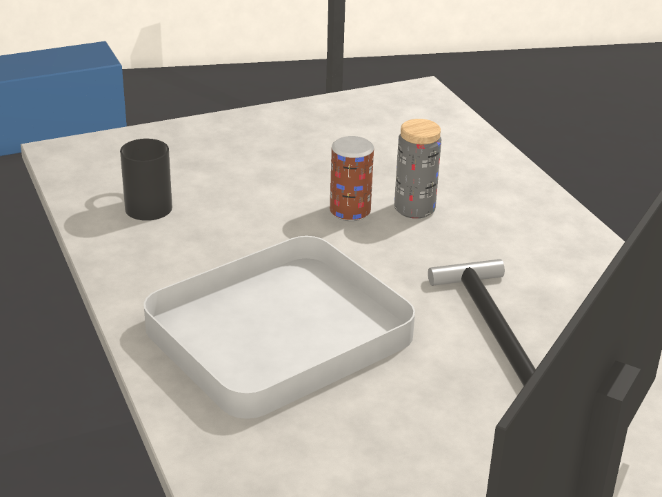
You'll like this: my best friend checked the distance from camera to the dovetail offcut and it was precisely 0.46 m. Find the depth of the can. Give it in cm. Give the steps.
Physical span: about 13.4 cm
Edge pixels: (350, 221), (352, 136)
Apparent span = sqrt((352 - 350)^2 + (221 - 136)^2) = 85 px
Focal length: about 1170 px
Distance from the camera = focal length * physical span / apparent span = 1170 * 13.4 / 85 = 184.4 cm
